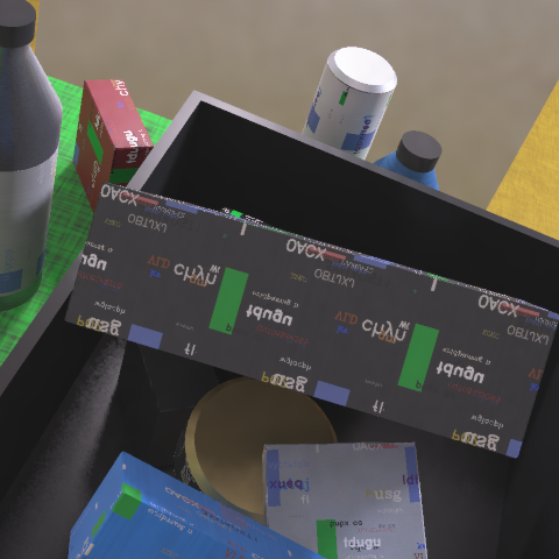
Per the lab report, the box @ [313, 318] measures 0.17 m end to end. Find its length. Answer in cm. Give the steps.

True span ≈ 17.0 cm (given)
Answer: 17.0 cm
